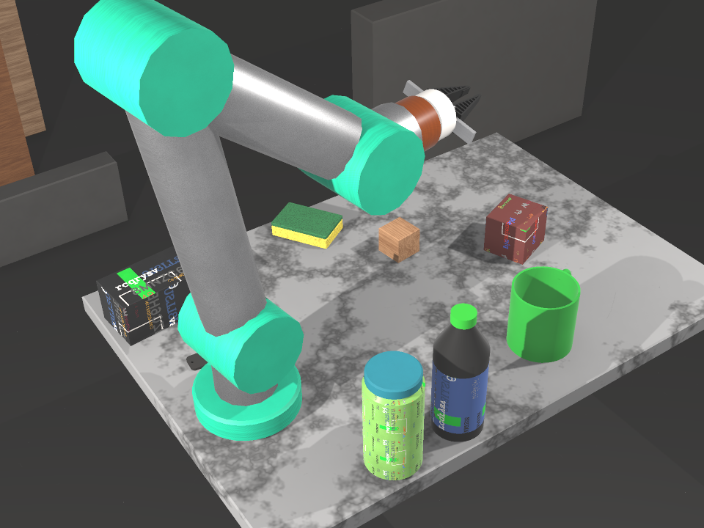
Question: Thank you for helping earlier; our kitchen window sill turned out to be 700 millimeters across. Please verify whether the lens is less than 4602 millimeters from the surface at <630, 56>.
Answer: yes

